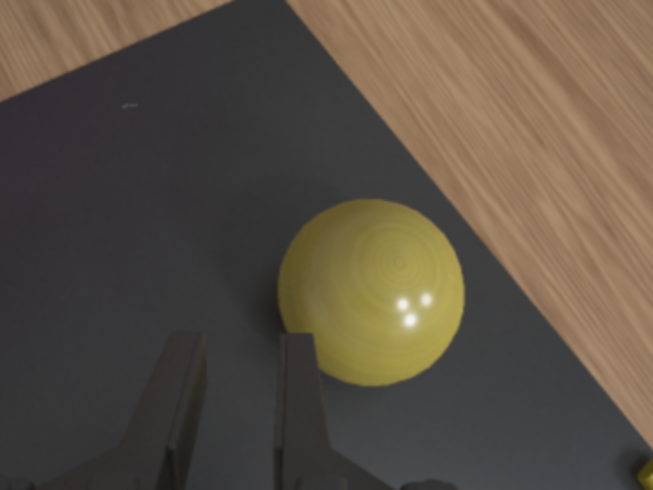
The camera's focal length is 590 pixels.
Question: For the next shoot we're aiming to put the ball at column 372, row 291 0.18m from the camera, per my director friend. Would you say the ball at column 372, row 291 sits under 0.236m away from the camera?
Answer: yes

